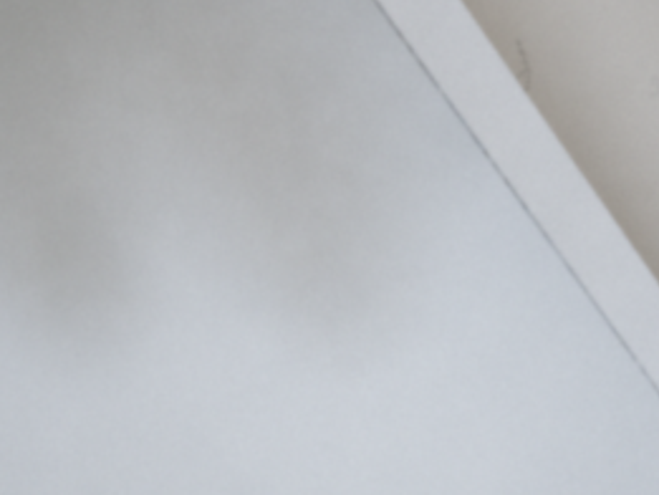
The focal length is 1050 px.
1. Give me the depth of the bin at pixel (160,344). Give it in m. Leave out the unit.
0.199
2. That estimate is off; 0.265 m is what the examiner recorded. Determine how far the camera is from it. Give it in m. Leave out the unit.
0.265
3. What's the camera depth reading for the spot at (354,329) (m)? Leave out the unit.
0.264
